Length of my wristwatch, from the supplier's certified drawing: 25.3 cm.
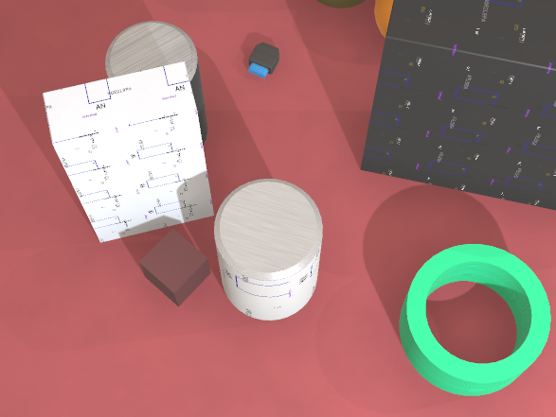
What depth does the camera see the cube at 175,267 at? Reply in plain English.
Estimated at 74.6 cm.

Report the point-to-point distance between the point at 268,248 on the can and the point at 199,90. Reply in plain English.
Estimated: 14.4 cm.

